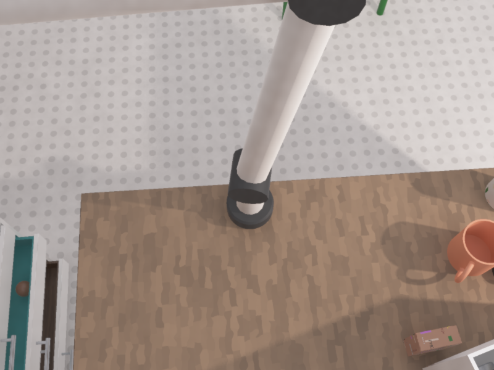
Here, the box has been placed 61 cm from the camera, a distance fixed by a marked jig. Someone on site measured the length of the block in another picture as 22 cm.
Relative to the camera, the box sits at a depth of 61 cm.
